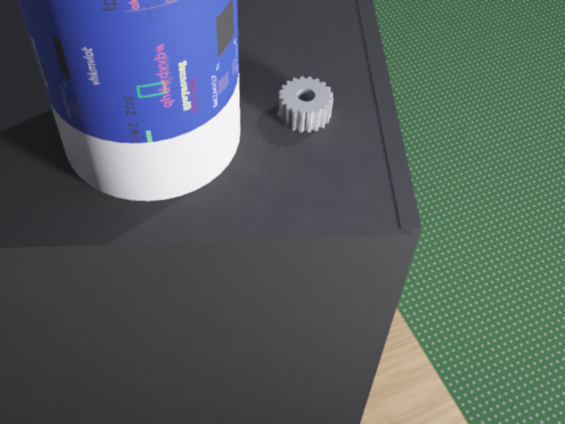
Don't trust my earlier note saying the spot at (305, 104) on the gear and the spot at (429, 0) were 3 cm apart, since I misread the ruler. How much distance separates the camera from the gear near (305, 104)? 36.5 cm
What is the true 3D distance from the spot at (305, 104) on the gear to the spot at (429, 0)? 252.7 cm
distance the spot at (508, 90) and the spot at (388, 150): 222.5 cm
